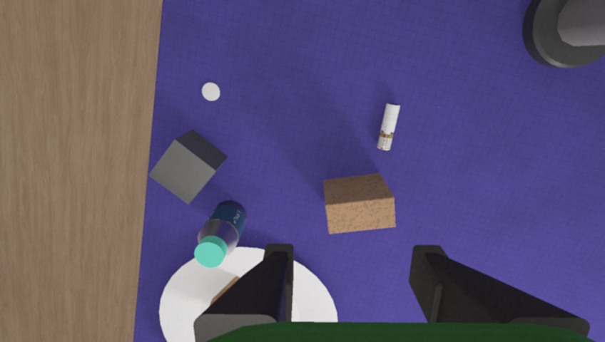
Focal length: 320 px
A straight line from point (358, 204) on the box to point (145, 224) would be 0.279 meters long.
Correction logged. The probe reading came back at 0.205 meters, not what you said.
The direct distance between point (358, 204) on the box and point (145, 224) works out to 0.205 meters.
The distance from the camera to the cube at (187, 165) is 0.248 meters.
